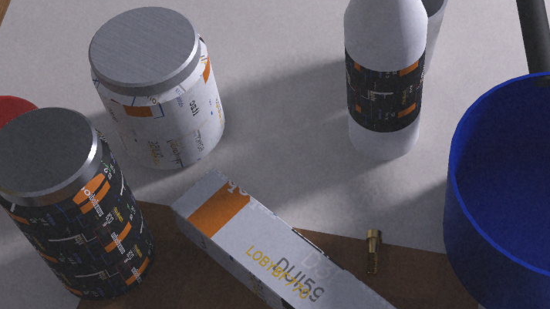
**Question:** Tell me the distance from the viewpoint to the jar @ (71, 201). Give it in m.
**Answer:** around 0.458 m

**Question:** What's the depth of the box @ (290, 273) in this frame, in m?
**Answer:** around 0.533 m

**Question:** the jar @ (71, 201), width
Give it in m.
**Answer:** around 0.069 m

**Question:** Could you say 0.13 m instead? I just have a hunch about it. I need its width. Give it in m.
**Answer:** around 0.069 m

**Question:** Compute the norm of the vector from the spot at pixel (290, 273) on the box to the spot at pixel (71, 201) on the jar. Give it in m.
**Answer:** around 0.154 m

